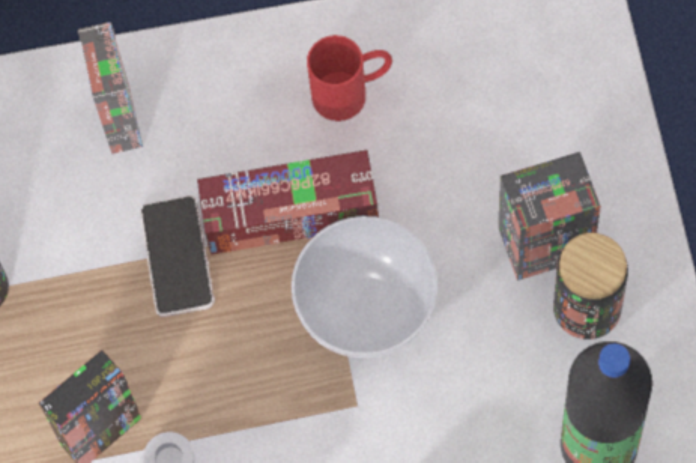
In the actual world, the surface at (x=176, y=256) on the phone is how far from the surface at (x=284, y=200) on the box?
Approximately 0.5 feet
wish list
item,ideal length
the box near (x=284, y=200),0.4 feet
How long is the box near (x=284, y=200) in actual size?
Approximately 0.6 feet
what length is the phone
Approximately 0.4 feet
